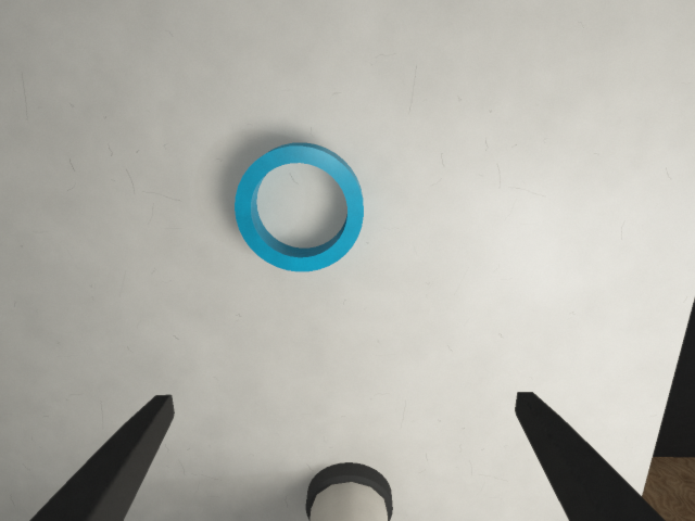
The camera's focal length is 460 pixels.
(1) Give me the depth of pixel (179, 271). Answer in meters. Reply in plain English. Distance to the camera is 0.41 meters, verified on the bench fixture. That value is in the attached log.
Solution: That's 0.41 meters.
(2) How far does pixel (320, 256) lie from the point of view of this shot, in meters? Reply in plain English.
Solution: The depth is 0.377 meters.
